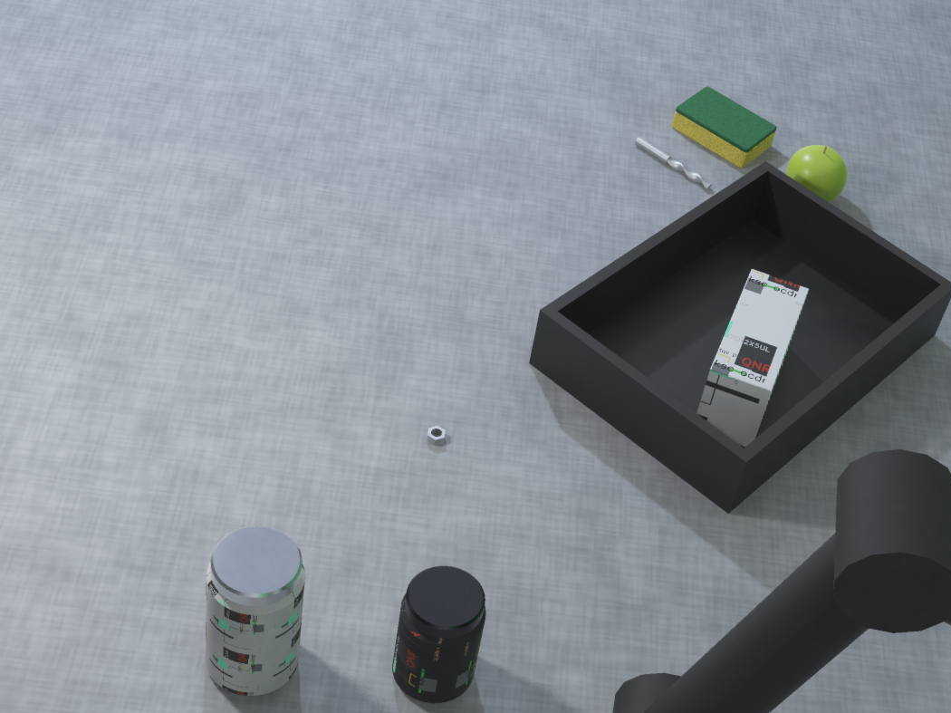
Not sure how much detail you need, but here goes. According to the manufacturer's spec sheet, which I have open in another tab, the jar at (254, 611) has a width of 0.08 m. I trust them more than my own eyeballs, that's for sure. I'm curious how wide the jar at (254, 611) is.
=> 0.08 m.
